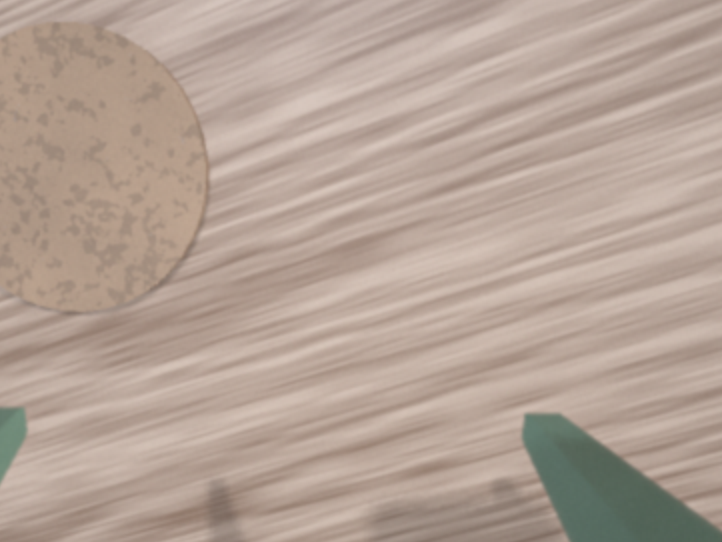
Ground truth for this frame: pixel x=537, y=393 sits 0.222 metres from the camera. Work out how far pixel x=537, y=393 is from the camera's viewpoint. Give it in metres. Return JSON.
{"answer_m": 0.222}
